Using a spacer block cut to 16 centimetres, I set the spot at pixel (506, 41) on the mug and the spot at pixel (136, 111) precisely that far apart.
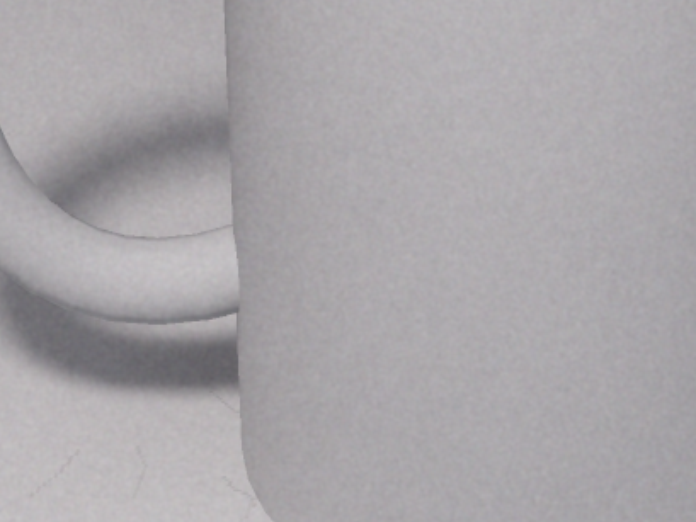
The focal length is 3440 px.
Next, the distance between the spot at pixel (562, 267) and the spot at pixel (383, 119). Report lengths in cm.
It comes to 2.7 centimetres.
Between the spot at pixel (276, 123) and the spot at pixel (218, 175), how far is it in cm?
I get 11 centimetres.
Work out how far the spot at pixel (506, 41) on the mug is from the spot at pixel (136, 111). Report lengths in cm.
It comes to 16 centimetres.
